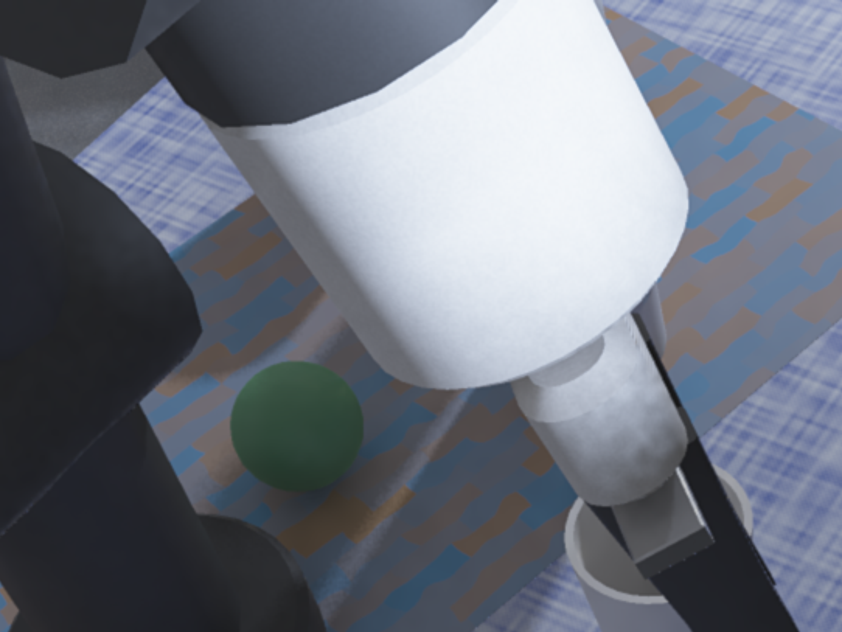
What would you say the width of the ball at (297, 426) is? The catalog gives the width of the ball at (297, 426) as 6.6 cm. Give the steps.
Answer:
True span ~ 6.6 cm (your figure)
Answer: 6.6 cm
